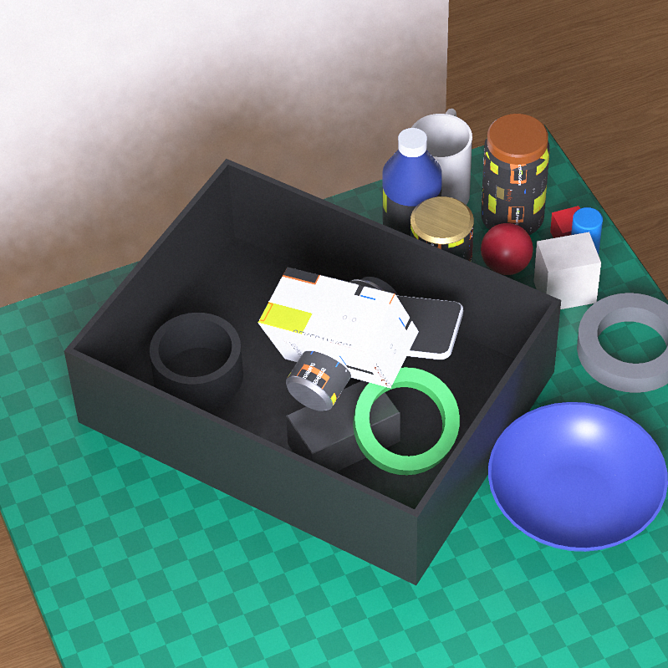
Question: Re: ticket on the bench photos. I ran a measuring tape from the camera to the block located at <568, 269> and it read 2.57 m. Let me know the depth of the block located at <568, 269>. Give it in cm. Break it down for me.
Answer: Distance from the camera = 257.0 cm (from the question)
There's nothing to calculate: the depth is 257.0 cm.
